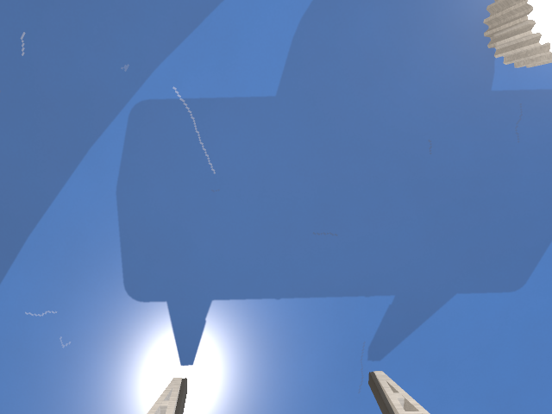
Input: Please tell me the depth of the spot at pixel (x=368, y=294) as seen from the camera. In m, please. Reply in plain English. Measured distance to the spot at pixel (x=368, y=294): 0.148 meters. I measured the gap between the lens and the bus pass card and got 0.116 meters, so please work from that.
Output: The distance from the camera to the spot at pixel (x=368, y=294) is 0.148 meters.
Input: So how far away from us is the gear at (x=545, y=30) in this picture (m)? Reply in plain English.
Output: The camera is separated from the gear at (x=545, y=30) by 0.115 meters.
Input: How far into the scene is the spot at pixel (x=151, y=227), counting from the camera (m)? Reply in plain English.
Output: The scene depth at the spot at pixel (x=151, y=227) is 0.136 meters.
